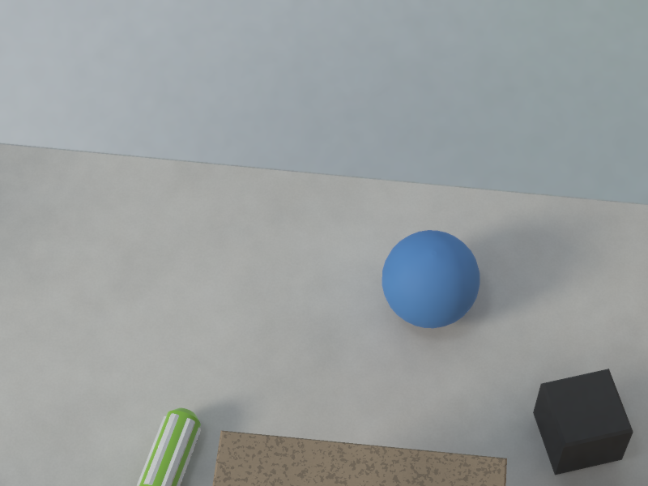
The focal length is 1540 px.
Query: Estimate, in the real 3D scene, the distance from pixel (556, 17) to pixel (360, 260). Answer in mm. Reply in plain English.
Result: Measured in 3D, the distance from pixel (556, 17) to pixel (360, 260) is 1045 mm.
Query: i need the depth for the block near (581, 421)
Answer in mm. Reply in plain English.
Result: The distance between the lens and the block near (581, 421) is 627 mm.
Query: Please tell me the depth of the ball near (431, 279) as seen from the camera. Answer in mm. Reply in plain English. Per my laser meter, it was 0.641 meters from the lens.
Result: The ball near (431, 279) has a depth from the camera of 641 mm.
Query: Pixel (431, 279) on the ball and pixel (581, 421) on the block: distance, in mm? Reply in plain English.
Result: Pixel (431, 279) on the ball and pixel (581, 421) on the block are 85 mm apart.
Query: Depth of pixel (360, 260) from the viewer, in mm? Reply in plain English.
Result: Pixel (360, 260) sits 692 mm from the camera.
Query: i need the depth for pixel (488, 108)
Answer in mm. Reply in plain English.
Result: Seen from the camera, pixel (488, 108) lies at a depth of 1595 mm.
